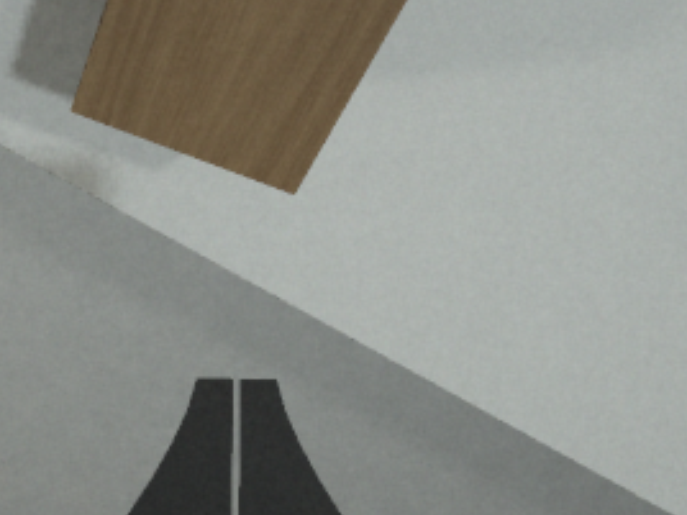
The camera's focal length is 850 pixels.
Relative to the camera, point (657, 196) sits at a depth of 30.6 cm.
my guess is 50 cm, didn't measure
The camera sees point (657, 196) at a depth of 30.6 cm.
